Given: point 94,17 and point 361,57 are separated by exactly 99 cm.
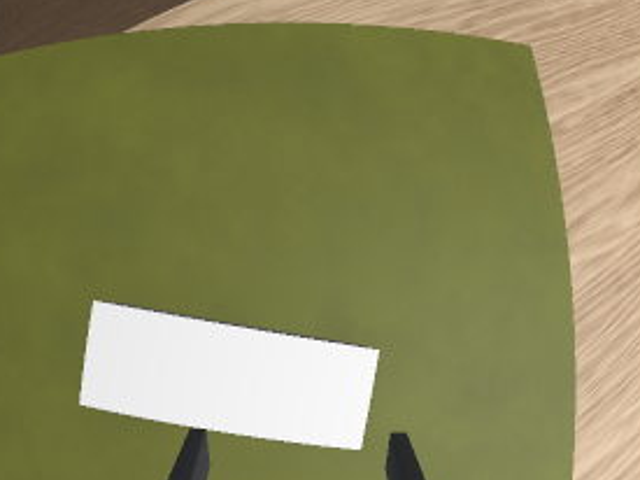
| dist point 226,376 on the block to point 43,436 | 9.8 cm |
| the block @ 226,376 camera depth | 16.4 cm |
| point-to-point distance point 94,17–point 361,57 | 99 cm |
